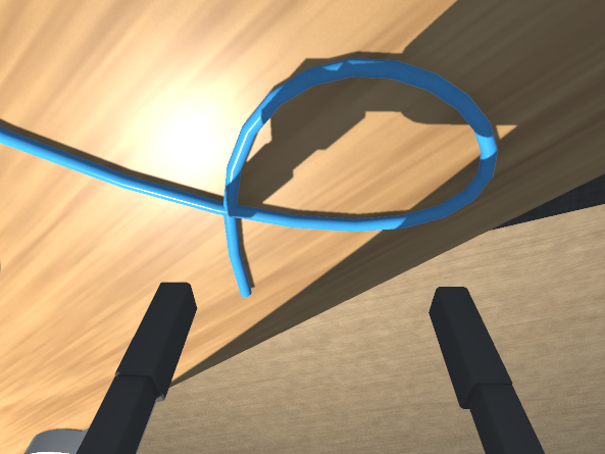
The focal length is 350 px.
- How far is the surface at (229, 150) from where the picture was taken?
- 14.1 centimetres
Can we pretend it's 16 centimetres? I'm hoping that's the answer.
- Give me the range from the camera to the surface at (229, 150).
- 14.1 centimetres
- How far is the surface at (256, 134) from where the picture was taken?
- 13.6 centimetres
